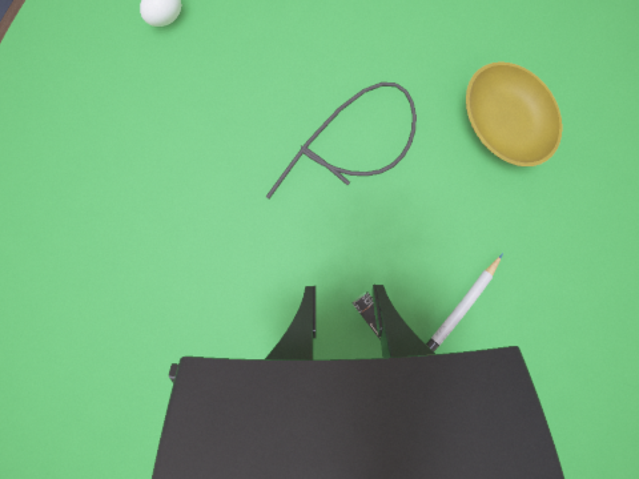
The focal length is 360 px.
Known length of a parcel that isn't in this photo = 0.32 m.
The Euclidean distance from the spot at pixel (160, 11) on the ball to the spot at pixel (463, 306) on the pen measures 0.36 m.
